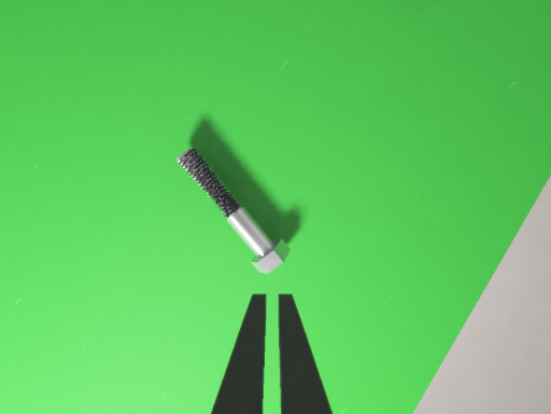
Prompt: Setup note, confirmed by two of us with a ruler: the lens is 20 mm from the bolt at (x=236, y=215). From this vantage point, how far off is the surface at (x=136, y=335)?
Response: Roughly 24.2cm from the viewpoint.

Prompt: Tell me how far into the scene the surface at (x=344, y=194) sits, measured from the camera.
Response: 21.6cm from the camera.

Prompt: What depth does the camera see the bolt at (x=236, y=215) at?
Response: Roughly 20cm. The 20 mm figure must have the wrong number or unit.

